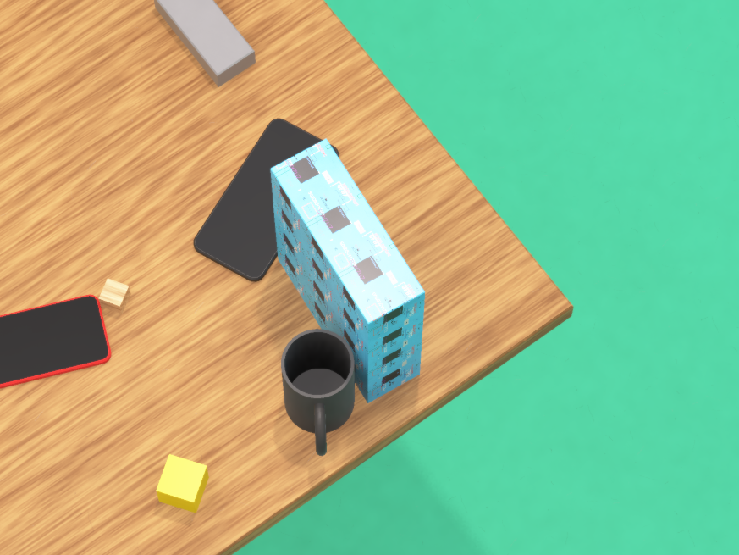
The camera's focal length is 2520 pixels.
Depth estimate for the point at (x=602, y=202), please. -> Estimated at 3.19 meters.
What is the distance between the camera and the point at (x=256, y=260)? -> The depth is 2.39 meters.
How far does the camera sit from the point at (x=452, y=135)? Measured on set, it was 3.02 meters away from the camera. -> That's 3.02 meters.
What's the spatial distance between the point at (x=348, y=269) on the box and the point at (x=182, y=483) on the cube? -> It comes to 0.26 meters.
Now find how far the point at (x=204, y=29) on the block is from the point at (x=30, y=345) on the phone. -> Straight line: 0.34 meters.
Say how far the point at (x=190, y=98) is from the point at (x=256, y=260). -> Straight line: 0.17 meters.
